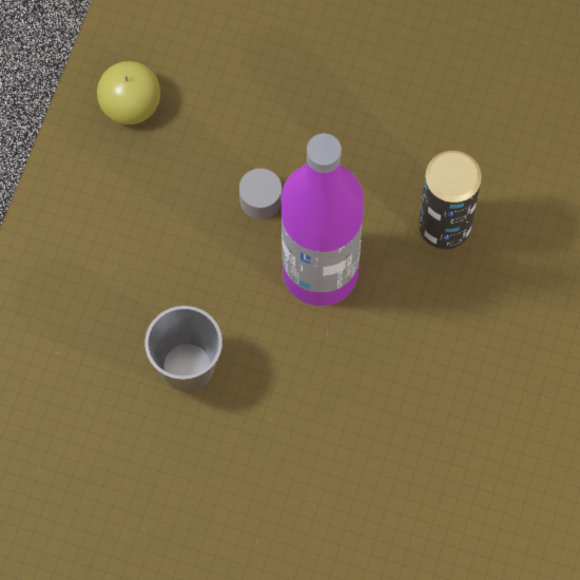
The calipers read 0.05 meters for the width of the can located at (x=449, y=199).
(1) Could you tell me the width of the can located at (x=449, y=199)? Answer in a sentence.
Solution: For the can located at (x=449, y=199), the width is 0.05 meters.
